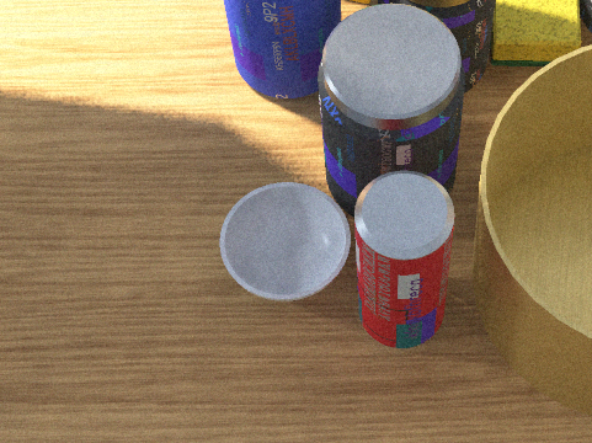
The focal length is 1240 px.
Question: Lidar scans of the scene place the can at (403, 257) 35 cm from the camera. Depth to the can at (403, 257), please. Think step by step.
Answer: Depth = 35.0 cm (given)
Answer: 35.0 cm
